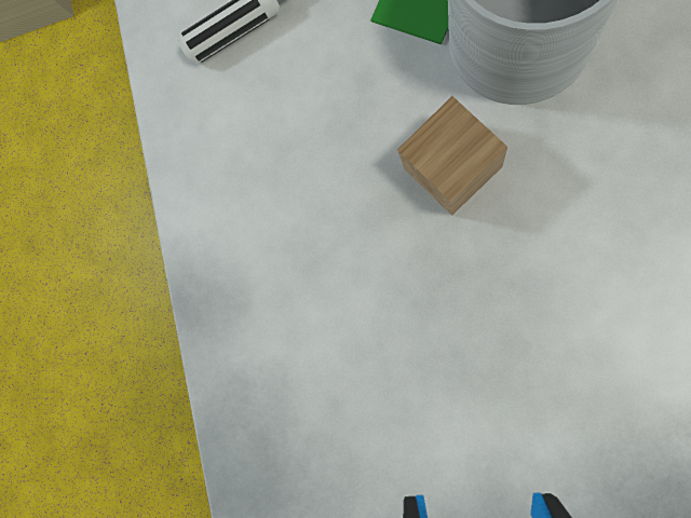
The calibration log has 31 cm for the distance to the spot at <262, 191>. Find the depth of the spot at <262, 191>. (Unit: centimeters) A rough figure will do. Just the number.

31

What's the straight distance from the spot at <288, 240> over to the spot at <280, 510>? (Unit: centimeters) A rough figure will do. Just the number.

13

